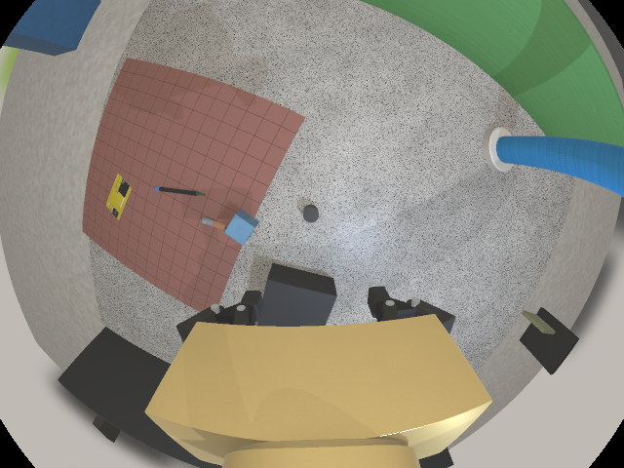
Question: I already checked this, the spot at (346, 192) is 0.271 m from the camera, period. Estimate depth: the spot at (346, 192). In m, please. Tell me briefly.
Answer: Depth: 0.271 m.

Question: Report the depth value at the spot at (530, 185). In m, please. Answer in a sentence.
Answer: The depth is 0.264 m.

